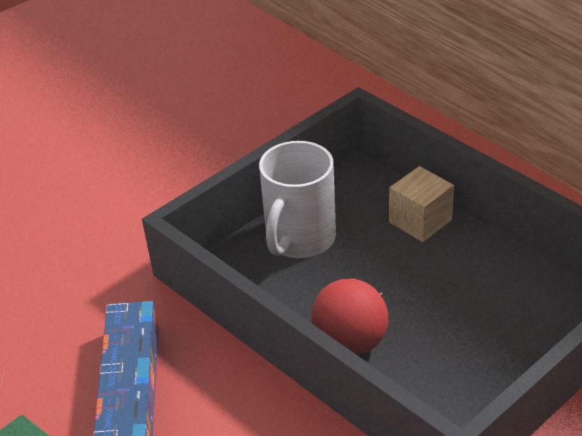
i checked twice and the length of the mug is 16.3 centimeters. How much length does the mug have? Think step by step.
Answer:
Physical size = 16.3 cm (as stated)
So the length is 16.3 cm.
